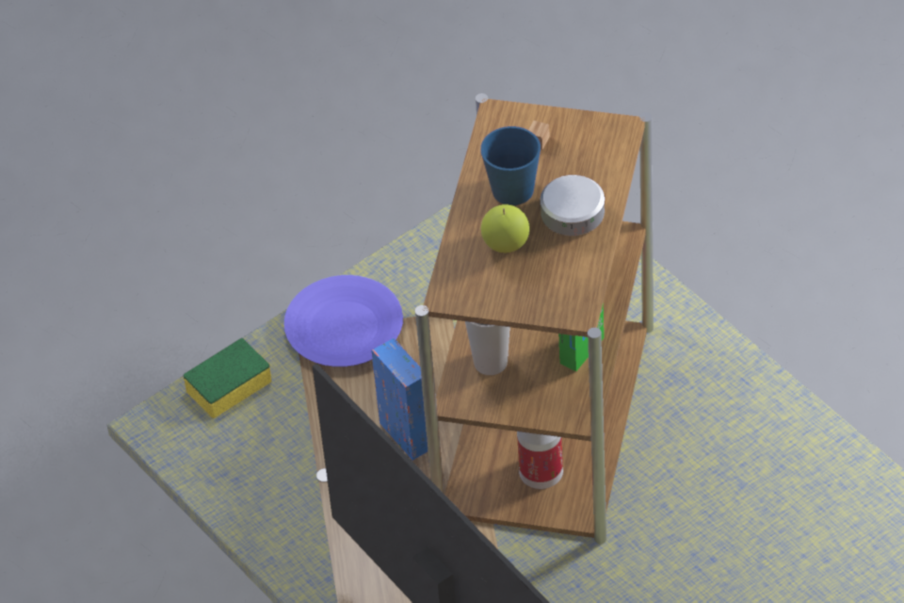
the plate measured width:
0.18 meters.
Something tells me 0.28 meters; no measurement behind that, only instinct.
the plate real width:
0.18 meters.
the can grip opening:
0.08 meters.
